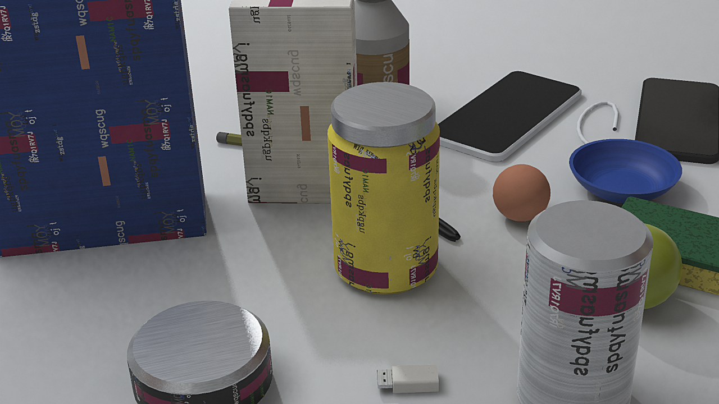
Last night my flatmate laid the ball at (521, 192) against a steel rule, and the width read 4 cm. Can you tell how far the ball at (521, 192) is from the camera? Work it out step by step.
Real size ≈ 4.0 cm (as stated)
Opposite edges: (492, 193), (550, 193)
Size in the image = 550 - 492 = 58 px
Focal length ≈ 1060 px
Distance = focal length · real size / size in the image = 1060 · 4.0 / 58 = 73.1 cm
